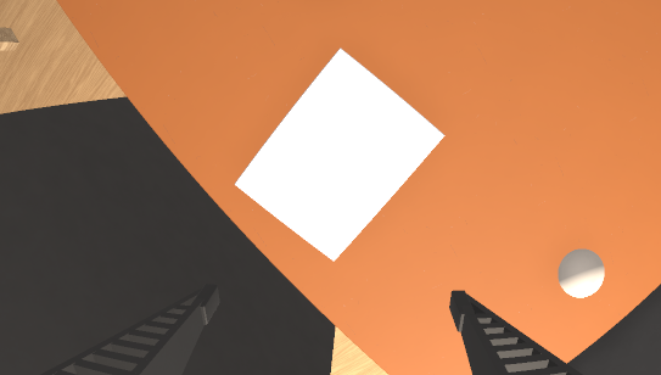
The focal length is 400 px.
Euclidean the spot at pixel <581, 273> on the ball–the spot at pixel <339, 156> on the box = 0.34m
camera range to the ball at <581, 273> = 0.43m
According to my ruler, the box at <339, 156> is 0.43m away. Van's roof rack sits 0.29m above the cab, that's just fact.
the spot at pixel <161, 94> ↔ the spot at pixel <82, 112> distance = 0.63m
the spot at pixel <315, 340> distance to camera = 1.15m
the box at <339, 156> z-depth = 0.43m
